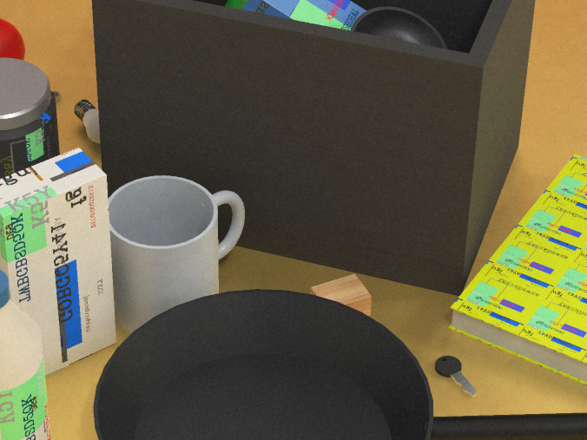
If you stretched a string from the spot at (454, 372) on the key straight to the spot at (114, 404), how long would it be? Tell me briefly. About 0.26 meters.
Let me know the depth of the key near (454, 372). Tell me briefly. About 1.47 meters from the camera.
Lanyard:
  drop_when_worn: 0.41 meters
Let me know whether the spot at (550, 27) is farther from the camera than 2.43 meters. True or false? false
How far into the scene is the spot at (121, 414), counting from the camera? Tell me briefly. 1.41 meters or so.
